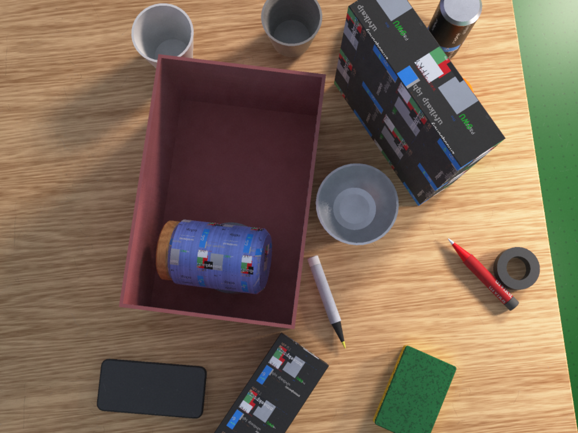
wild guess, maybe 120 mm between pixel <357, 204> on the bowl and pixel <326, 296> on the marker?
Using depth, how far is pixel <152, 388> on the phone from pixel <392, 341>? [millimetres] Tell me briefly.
It's about 326 mm.

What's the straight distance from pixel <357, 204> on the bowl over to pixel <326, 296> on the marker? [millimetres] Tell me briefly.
~134 mm

